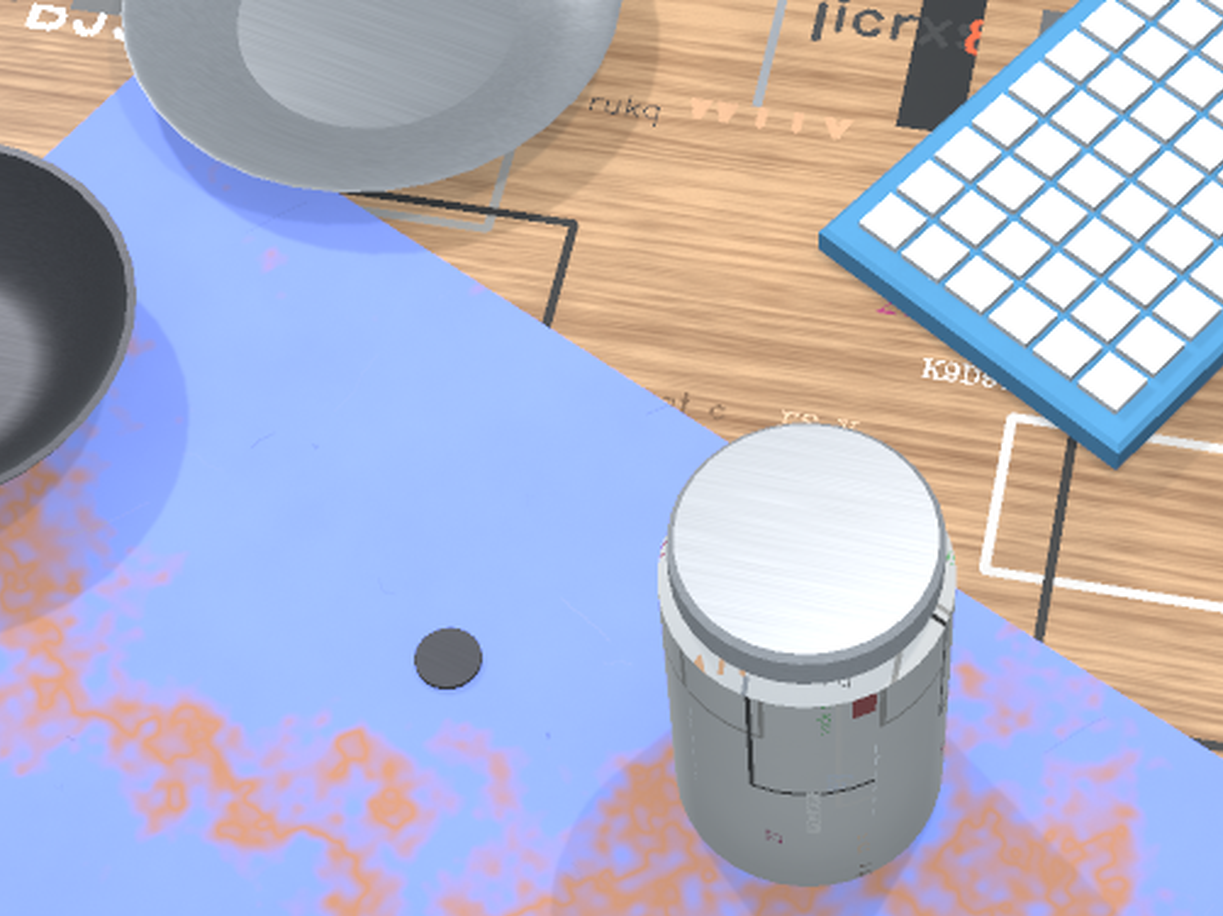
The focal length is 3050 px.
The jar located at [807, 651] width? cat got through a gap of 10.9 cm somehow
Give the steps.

Distance ≈ 82.5 cm
Edges: (663, 654), (948, 654)
Size in the image = 948 − 663 = 285 px
Real size = distance × size in the image / focal length = 82.5 × 285 / 3050 = 7.7 cm
